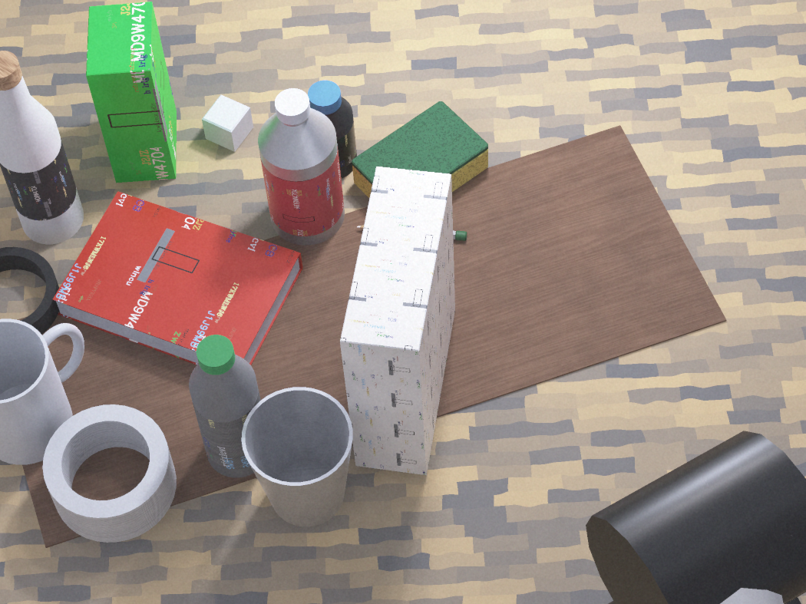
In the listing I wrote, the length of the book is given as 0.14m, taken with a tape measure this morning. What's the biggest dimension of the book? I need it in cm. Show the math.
Real span = 14.0 cm (your figure)
So the length is 14.0 cm.
